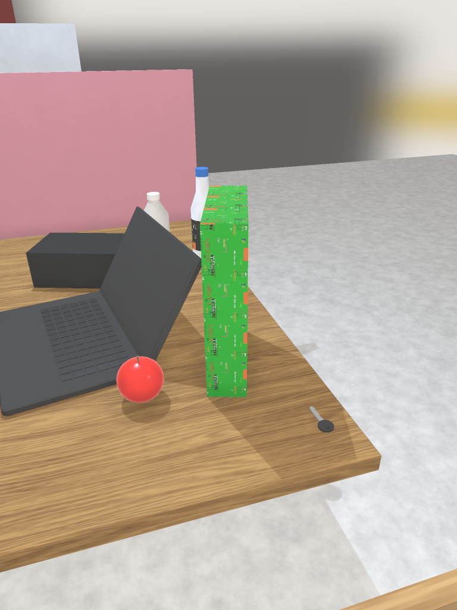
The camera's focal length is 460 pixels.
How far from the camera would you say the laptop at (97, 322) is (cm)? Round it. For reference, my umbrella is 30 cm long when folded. 88 cm
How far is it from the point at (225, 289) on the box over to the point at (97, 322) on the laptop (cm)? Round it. 36 cm
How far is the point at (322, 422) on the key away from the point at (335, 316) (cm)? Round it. 175 cm
